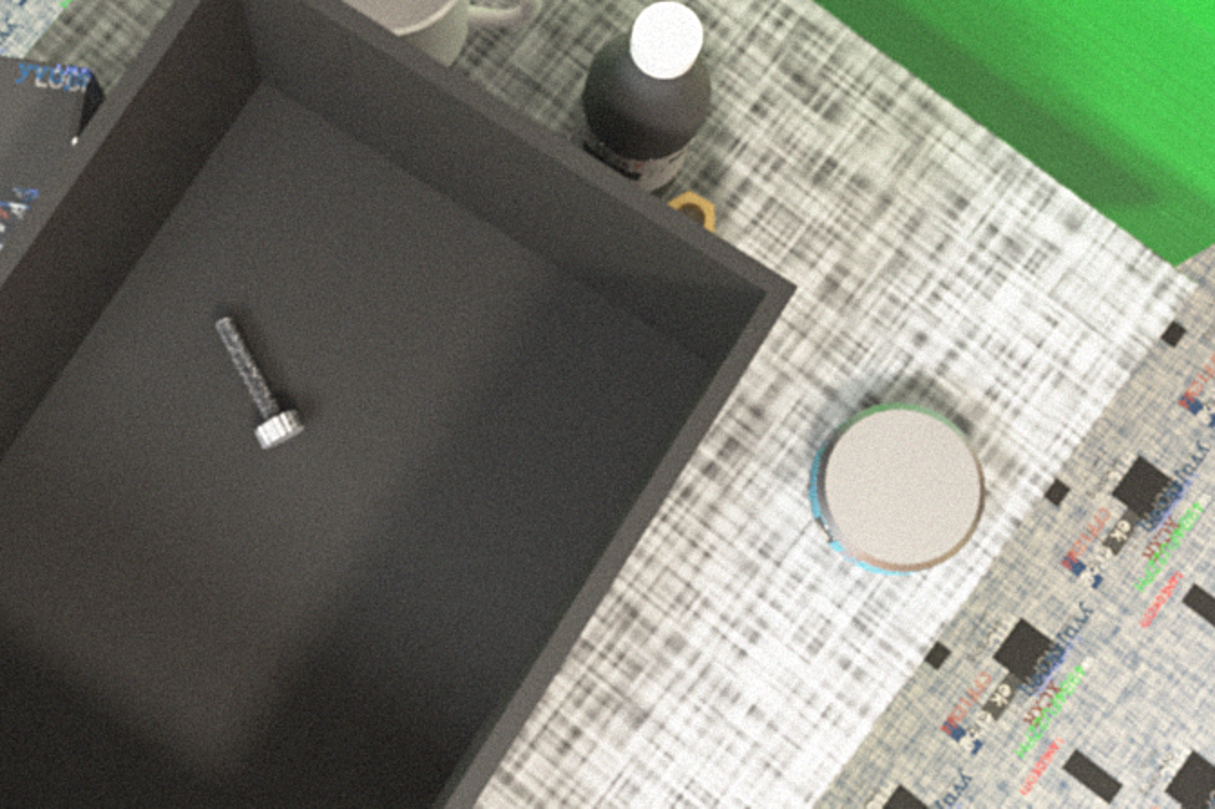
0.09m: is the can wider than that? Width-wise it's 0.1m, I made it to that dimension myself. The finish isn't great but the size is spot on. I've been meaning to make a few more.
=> Yes
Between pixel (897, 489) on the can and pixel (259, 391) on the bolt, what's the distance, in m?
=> 0.37m
